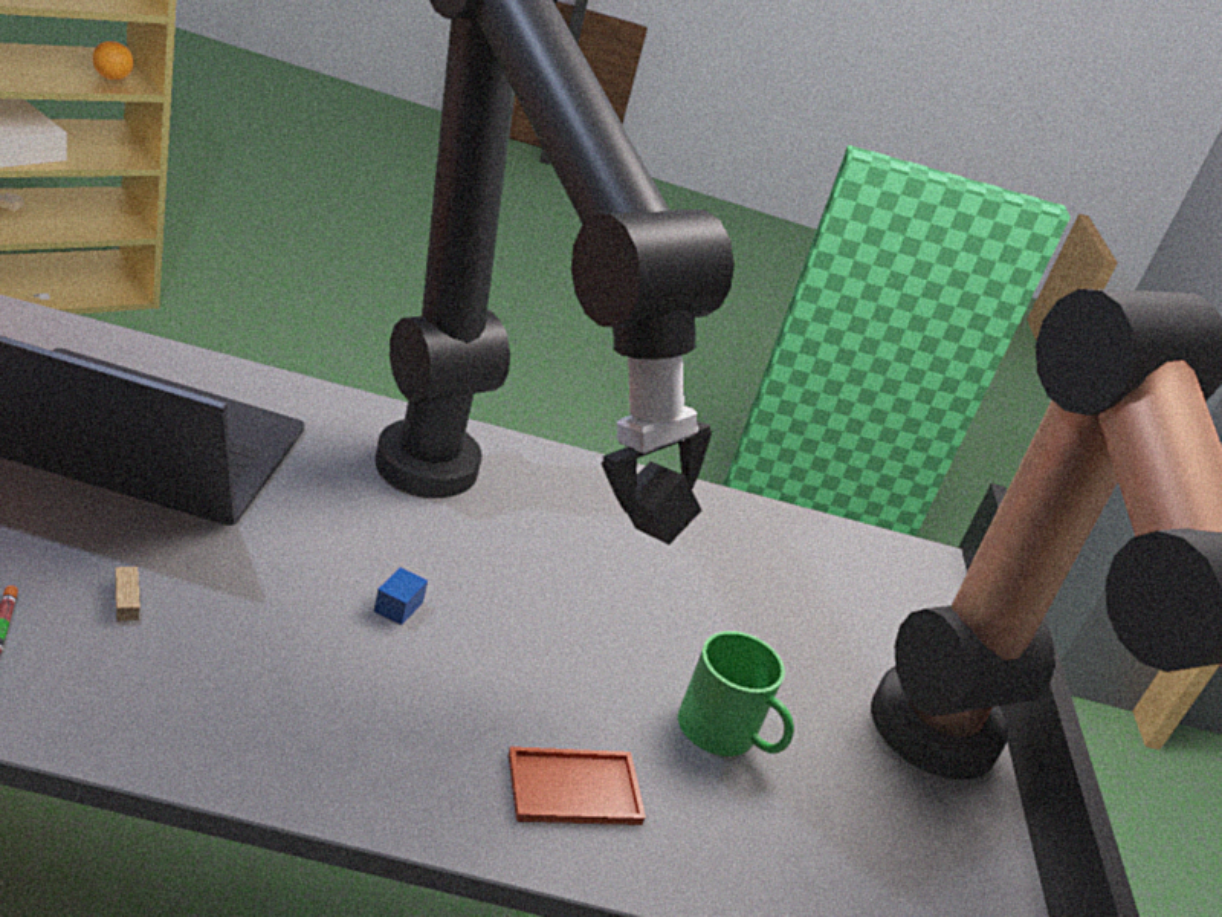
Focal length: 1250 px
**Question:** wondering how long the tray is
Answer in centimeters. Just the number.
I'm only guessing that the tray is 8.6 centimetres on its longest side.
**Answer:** 11.7

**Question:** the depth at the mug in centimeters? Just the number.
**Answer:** 117.7

